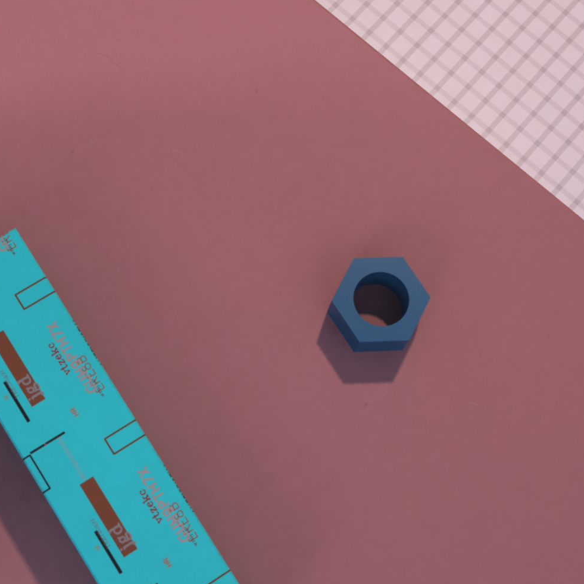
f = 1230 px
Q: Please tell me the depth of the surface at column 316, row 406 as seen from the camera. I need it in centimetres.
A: 55.1 centimeters
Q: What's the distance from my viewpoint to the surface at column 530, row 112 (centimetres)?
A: 164.2 centimeters
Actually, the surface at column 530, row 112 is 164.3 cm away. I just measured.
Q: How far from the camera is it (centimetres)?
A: 164.3 centimeters
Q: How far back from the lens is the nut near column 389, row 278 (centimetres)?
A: 55.5 centimeters
